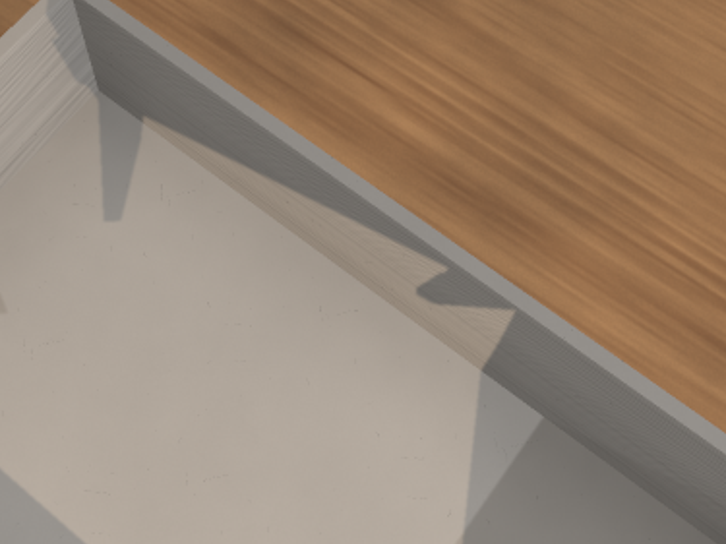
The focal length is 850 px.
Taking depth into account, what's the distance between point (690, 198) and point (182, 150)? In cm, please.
17.2 cm
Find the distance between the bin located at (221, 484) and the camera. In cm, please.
24.9 cm
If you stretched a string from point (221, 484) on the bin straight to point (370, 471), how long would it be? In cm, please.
4.5 cm
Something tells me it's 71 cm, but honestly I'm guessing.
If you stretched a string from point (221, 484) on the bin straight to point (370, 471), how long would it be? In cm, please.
4.5 cm
